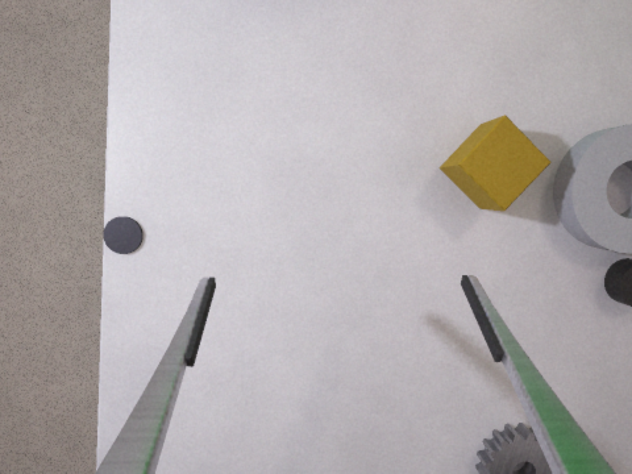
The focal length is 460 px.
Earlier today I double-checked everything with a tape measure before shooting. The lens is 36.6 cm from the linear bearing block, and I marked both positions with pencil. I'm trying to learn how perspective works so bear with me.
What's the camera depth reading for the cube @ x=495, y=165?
It's about 22.6 cm away.
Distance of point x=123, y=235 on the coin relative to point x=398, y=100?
17.1 cm or so.
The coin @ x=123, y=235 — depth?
Roughly 25.7 cm.
